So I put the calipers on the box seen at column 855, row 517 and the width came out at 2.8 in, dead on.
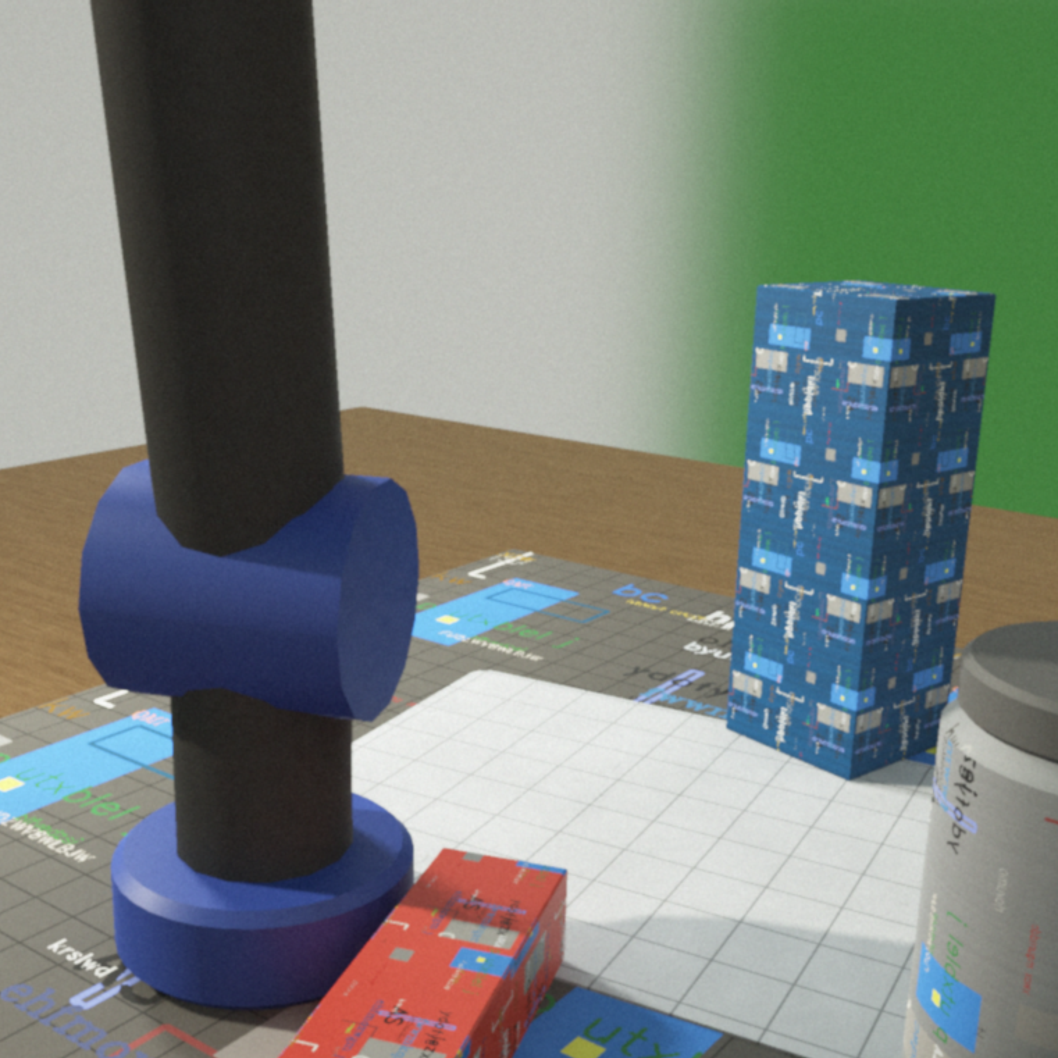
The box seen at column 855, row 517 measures 2.8 in across.
